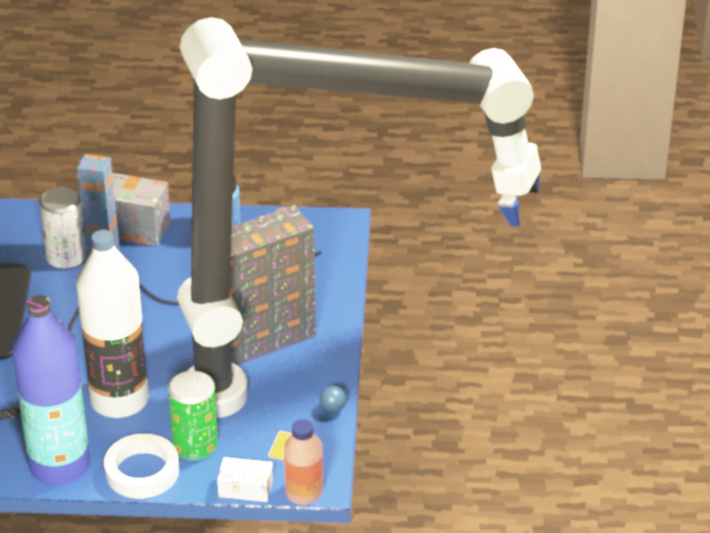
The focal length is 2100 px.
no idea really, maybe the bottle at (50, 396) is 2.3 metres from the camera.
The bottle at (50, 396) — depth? About 2.91 metres.
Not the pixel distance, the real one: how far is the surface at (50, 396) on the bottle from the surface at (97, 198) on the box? 0.5 metres
